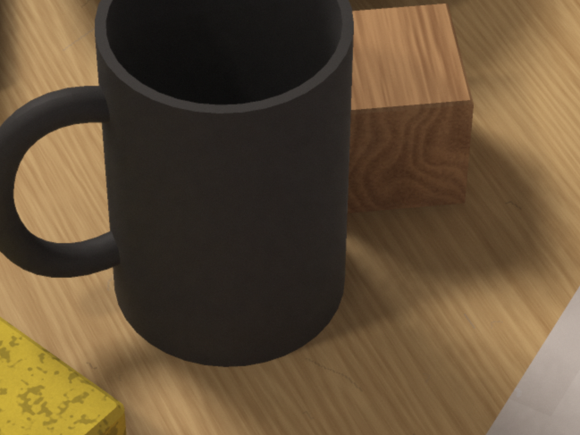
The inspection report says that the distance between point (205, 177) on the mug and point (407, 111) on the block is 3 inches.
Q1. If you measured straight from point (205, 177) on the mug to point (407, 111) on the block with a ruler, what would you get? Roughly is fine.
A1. 3 inches.

